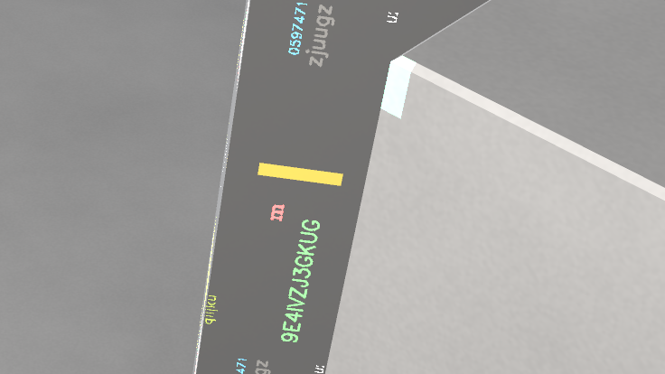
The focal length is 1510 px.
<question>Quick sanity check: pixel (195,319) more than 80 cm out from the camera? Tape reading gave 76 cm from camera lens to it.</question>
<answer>no</answer>
